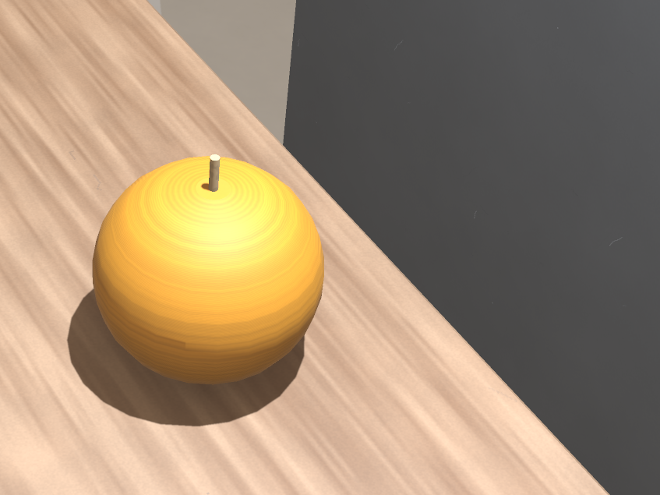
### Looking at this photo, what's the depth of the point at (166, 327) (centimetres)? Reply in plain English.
It's roughly 35.4 cm from the lens.

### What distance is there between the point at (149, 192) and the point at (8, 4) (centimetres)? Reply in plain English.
They're about 18.2 cm apart.

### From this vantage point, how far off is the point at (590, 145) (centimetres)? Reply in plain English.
Roughly 56.4 cm.

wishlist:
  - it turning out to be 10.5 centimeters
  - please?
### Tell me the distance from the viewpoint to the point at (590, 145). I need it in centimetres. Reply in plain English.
Estimated at 56.4 cm.

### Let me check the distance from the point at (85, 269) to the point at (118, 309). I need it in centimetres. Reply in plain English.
Roughly 6 cm in a straight line.

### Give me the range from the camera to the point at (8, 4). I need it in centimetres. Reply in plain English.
About 51.3 cm from the camera.

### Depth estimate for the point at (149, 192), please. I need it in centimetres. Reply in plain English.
I'd estimate 36.3 cm.

